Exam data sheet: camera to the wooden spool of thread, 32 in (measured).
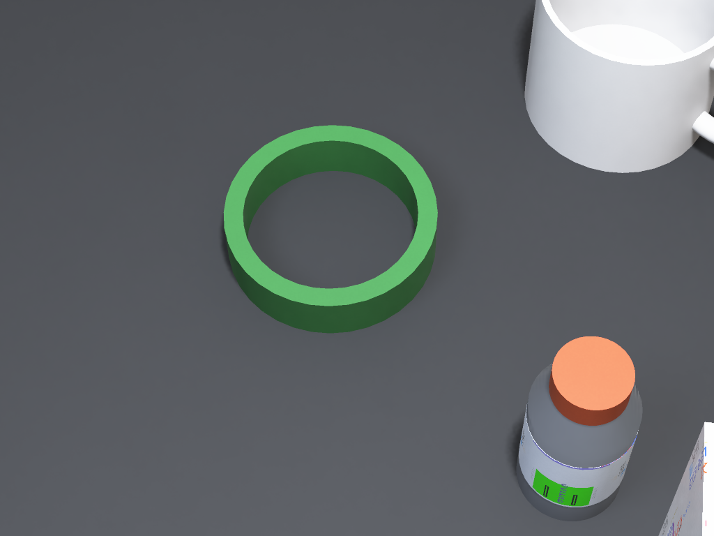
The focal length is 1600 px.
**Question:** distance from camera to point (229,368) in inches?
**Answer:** 26.9

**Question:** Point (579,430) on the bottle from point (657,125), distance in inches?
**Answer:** 6.9

